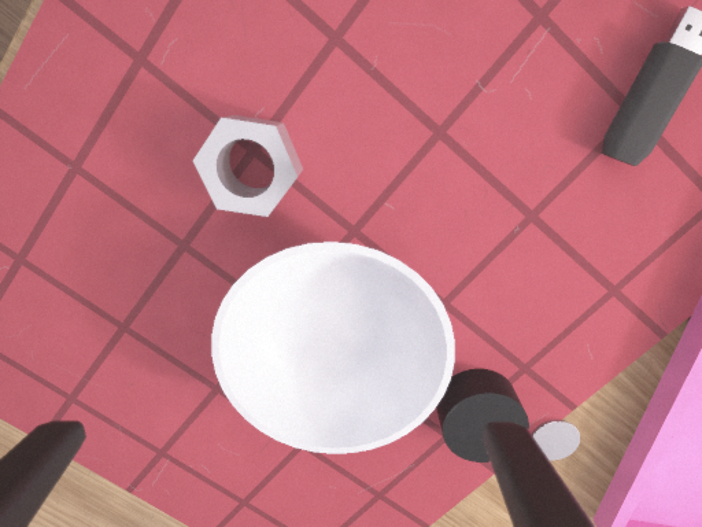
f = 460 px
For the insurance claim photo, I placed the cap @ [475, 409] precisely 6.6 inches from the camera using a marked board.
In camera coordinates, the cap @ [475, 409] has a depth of 6.6 inches.
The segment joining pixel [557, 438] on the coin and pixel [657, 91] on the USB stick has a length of 5.3 inches.
